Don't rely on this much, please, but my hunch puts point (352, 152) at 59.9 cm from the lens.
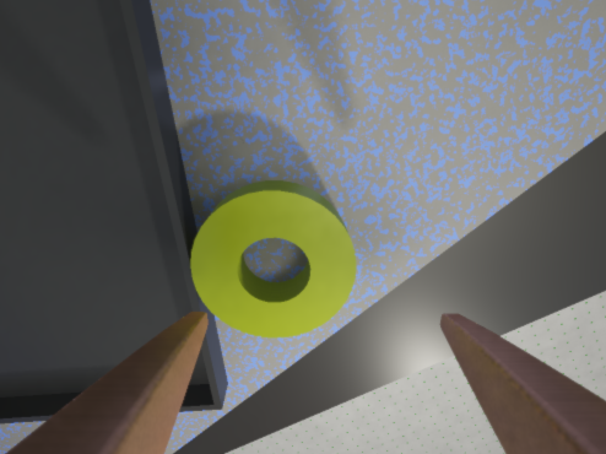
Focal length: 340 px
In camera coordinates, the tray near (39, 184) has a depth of 14.5 cm.
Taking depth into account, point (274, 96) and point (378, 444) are 128.4 cm apart.
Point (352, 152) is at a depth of 14.8 cm.
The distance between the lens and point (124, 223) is 15.3 cm.
